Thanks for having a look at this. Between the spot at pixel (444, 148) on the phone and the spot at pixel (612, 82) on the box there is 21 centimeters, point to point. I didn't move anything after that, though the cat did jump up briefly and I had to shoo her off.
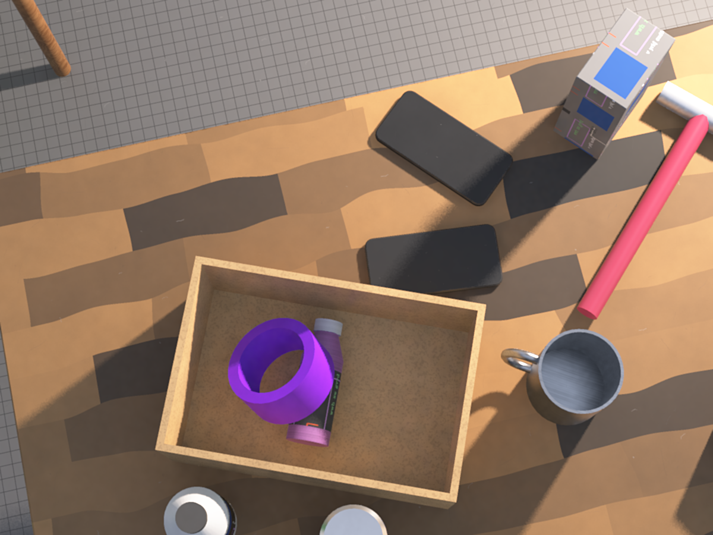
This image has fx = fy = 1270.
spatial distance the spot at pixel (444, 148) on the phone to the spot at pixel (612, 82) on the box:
21 centimeters
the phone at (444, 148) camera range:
135 centimeters
